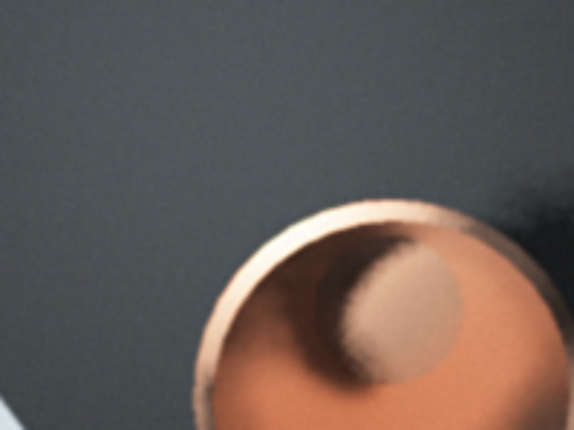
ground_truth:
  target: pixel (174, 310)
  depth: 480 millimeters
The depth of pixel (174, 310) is 480 millimeters.
